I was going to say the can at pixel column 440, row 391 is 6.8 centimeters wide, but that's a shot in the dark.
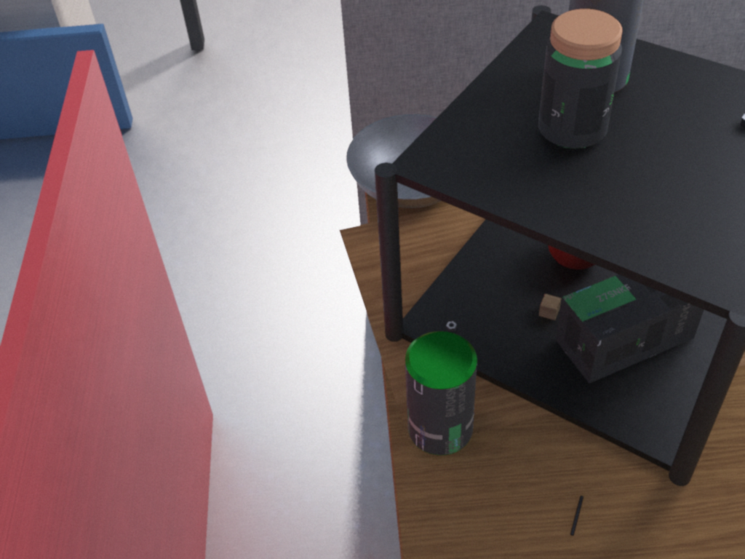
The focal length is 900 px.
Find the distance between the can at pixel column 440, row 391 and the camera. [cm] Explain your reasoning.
Physical size ≈ 6.3 cm
Edges: (407, 393), (474, 393)
Apparent size = 474 − 407 = 67 px
Distance from the camera = focal length × physical size / apparent size = 900 × 6.3 / 67 = 84.6 cm
